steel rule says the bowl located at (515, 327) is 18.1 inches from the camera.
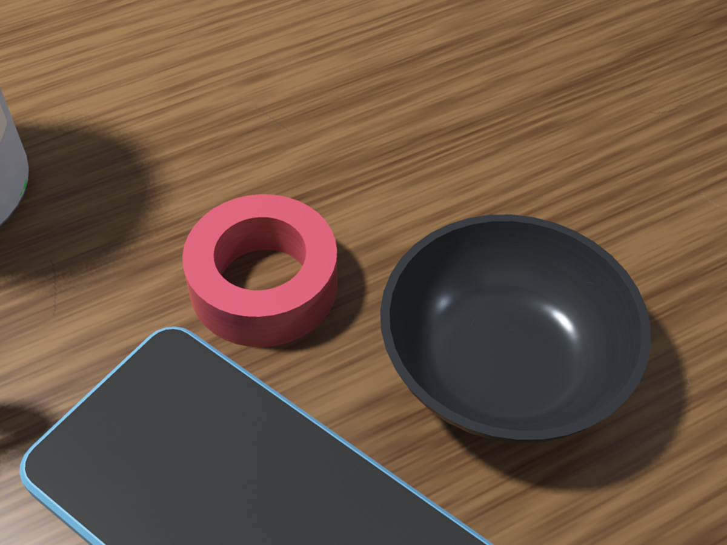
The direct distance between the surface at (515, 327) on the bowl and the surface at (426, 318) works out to 1.6 inches.
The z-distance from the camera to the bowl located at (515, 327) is 18.1 inches.
